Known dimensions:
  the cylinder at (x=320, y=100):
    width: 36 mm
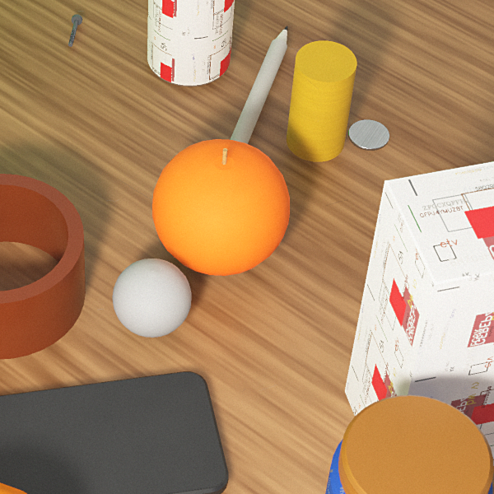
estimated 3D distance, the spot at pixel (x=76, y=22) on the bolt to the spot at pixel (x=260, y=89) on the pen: 140 mm
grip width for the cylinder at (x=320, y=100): 36 mm
